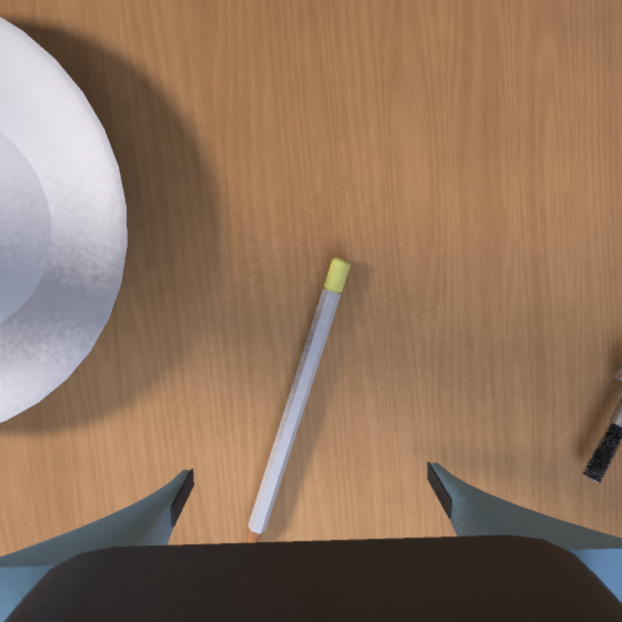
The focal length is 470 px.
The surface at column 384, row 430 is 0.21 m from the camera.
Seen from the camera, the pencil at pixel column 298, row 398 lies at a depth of 0.2 m.
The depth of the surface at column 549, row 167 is 0.2 m.
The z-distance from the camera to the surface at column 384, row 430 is 0.21 m.
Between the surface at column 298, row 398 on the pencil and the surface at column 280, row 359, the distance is 0.02 m.
